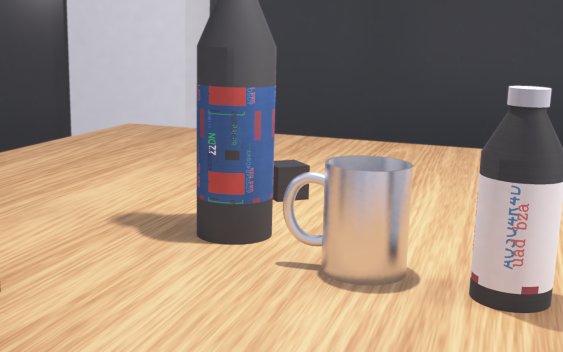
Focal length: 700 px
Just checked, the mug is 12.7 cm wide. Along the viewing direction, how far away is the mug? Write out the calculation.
Real span ≈ 12.7 cm (given)
Edge pixels: (283, 214), (409, 223)
Span in pixels = √((409 − 283)² + (223 − 214)²) = 126 px
Depth = focal length × real span ÷ span in pixels = 700 × 12.7 ÷ 126 = 70.6 cm
